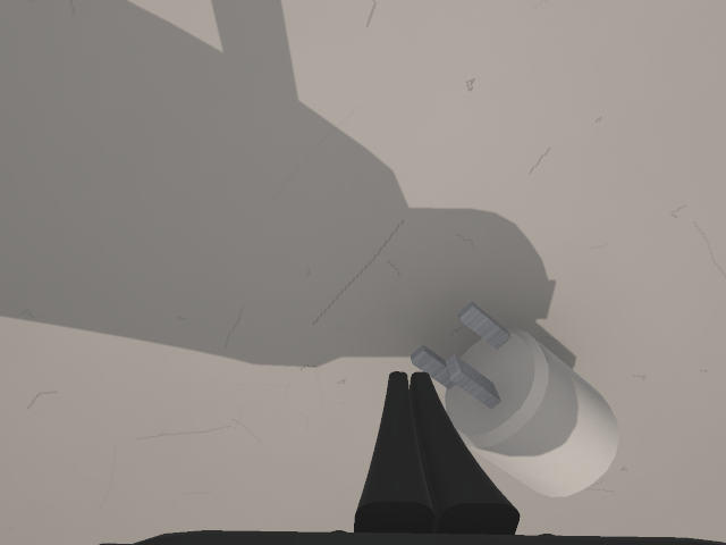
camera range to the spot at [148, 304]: 148 millimetres
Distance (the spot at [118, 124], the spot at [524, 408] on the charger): 137 millimetres
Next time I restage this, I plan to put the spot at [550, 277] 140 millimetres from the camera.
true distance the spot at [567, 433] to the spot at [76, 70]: 166 millimetres
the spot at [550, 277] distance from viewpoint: 149 millimetres
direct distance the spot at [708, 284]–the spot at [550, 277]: 56 millimetres
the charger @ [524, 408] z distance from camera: 124 millimetres
